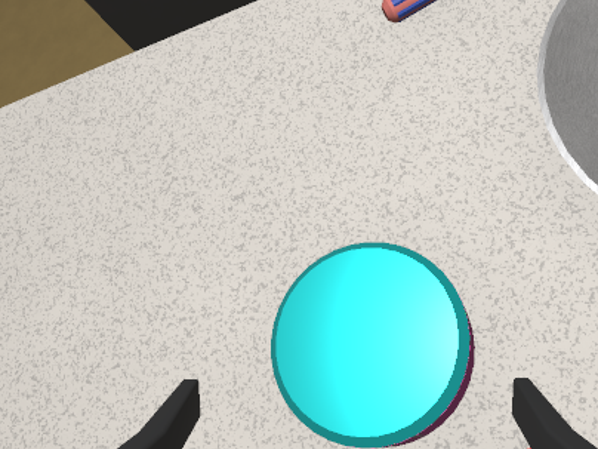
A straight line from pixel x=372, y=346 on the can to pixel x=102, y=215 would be 19 centimeters long.
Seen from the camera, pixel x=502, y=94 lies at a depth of 28 centimeters.
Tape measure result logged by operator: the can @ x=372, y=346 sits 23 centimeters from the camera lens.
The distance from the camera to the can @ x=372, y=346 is 23 centimeters.
